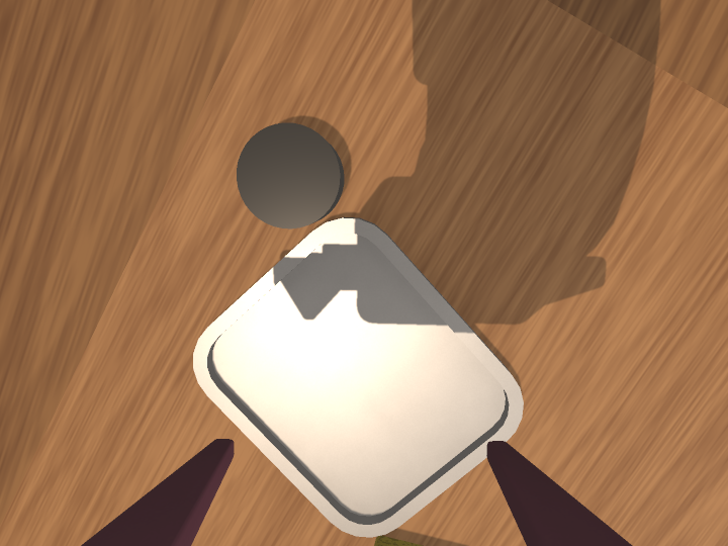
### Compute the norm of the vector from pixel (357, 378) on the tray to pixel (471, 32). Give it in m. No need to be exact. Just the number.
0.17

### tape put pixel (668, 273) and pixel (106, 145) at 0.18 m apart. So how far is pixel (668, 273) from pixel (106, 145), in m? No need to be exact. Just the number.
0.18

